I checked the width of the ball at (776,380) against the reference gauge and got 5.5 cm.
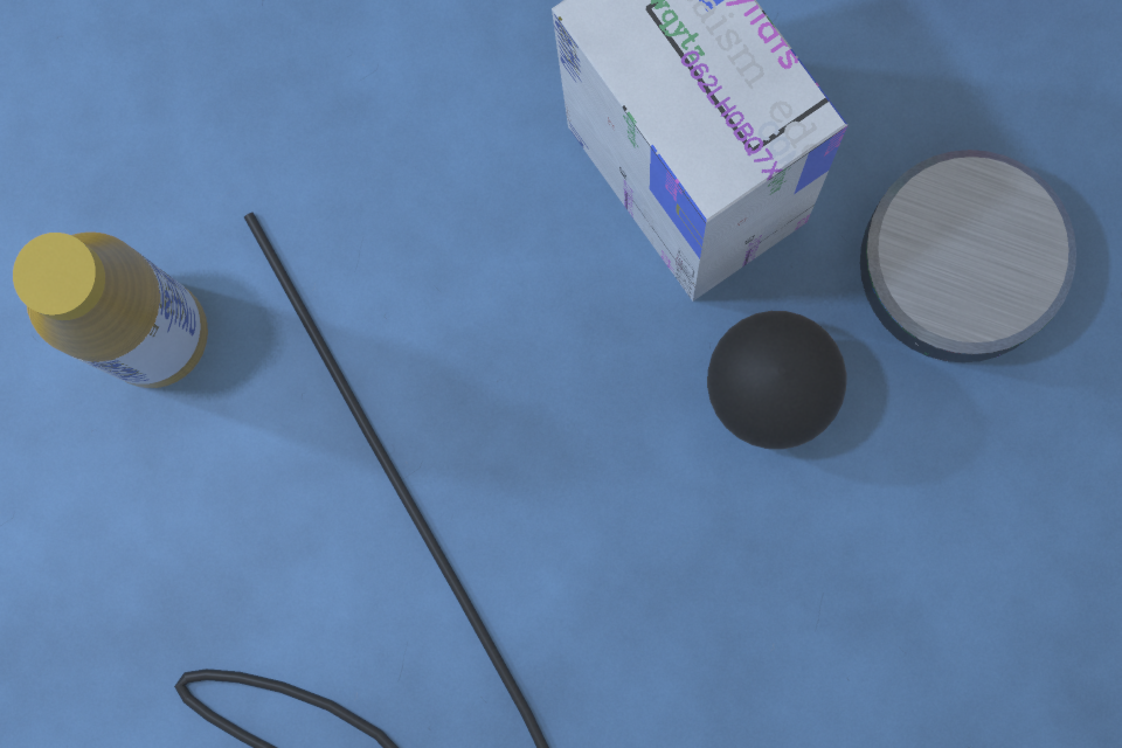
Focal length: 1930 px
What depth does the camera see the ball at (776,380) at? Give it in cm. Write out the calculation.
True span ≈ 5.5 cm, as given
Edge pixels: (707, 380), (845, 380)
Span in the image = 845 - 707 = 138 px
Distance = focal length · true span / span in the image = 1930 · 5.5 / 138 = 76.9 cm
